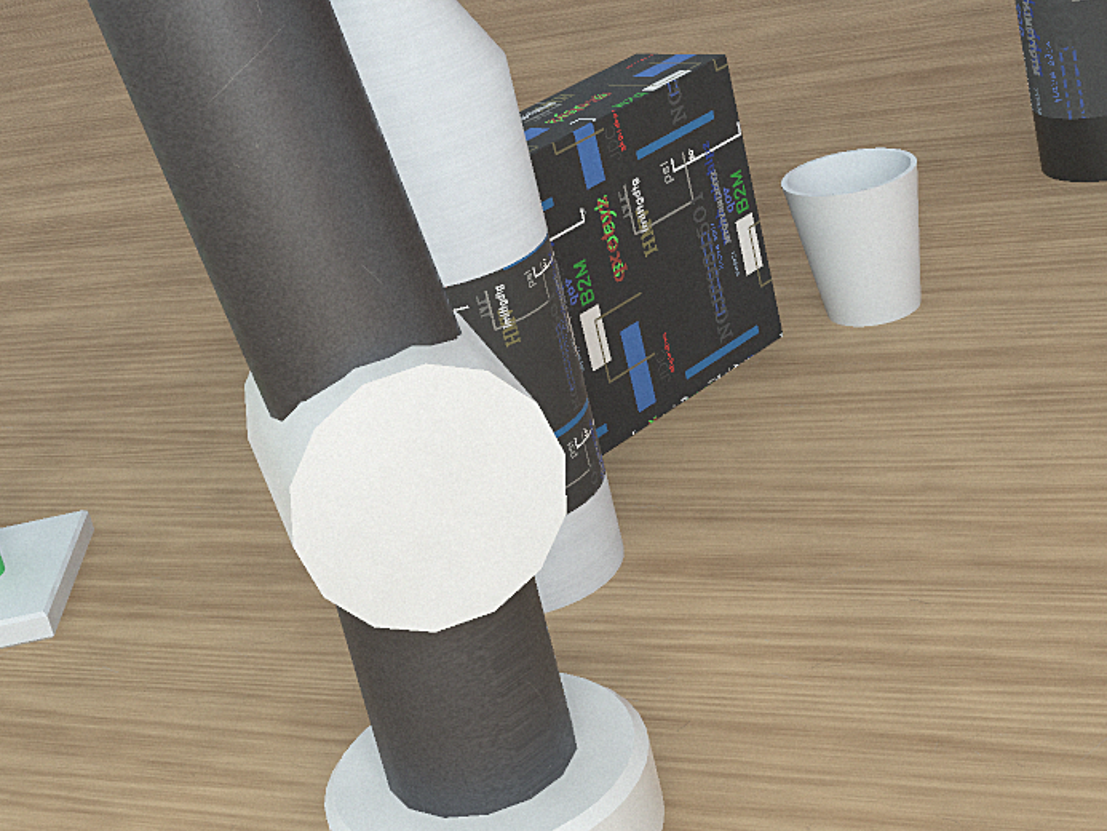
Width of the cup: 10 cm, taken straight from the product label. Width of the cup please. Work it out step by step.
Actual span = 10.0 cm (as stated)
So the width is 10.0 cm.
